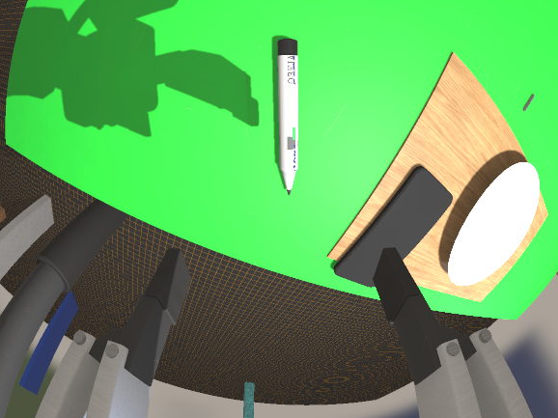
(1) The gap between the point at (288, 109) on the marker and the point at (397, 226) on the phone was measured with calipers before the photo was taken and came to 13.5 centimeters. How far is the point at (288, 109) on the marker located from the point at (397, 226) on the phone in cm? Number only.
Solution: 13.5
